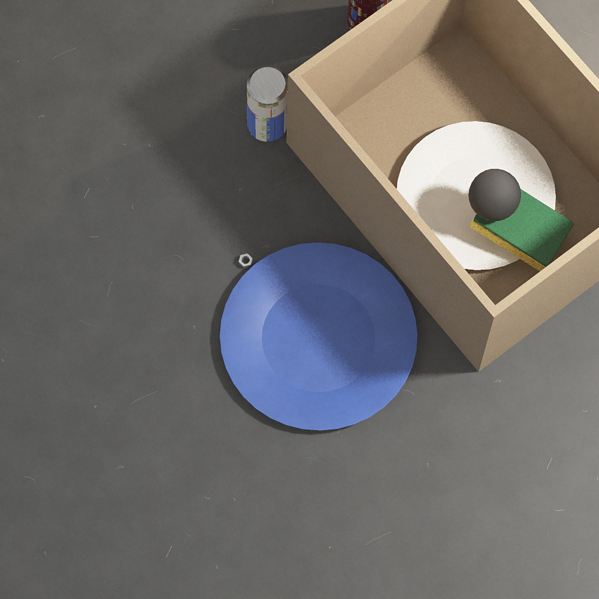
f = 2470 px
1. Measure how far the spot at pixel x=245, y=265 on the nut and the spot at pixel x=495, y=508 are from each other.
0.45 m
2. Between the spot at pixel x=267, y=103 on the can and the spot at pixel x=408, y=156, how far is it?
0.22 m
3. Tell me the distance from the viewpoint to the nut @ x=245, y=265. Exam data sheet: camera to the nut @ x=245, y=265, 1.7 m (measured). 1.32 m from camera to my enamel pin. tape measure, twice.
1.7 m
